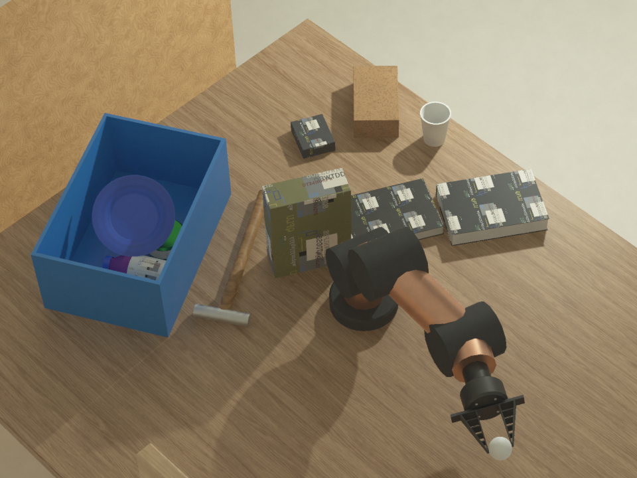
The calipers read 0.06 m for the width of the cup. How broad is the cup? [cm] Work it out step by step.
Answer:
Real span ≈ 6.0 cm (as stated)
No estimate is needed, so the answer is 6.0 cm.
